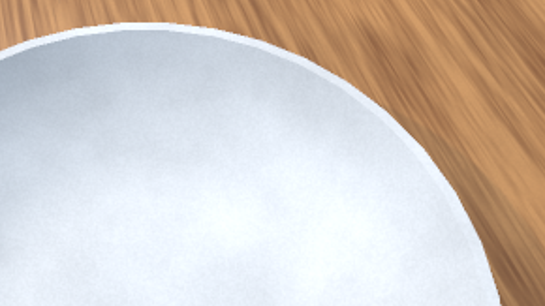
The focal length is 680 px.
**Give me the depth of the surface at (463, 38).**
Approximately 0.253 m.

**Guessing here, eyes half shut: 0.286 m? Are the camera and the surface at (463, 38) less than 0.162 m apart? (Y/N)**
N

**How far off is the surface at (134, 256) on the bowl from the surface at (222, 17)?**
It's about 0.1 m.

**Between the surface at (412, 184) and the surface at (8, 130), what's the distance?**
Roughly 0.108 m.

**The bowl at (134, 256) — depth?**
The bowl at (134, 256) sits about 0.183 m away.

